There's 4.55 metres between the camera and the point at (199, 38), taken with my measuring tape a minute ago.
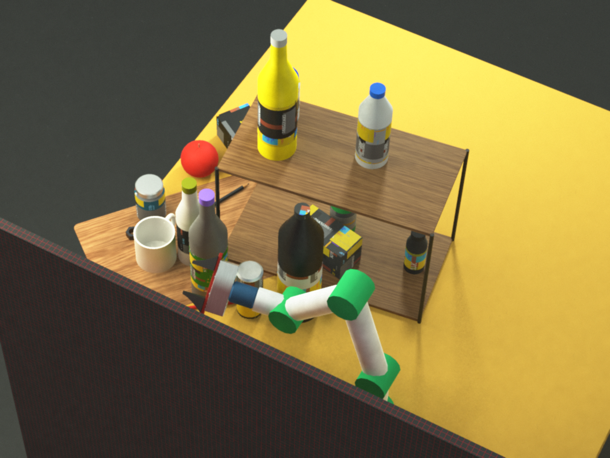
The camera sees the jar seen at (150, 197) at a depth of 3.14 metres.
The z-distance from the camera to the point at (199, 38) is 4.55 metres.
